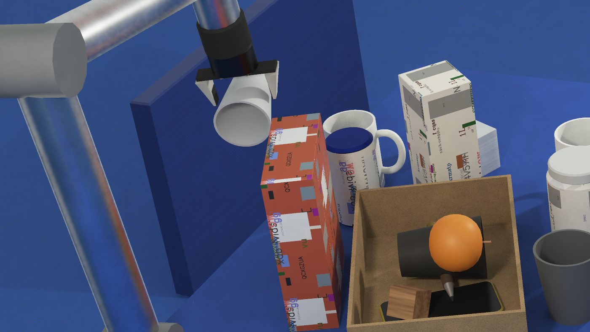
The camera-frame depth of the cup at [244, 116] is 6 feet.
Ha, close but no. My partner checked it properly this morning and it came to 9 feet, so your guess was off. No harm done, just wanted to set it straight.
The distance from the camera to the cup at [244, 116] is 9 feet.
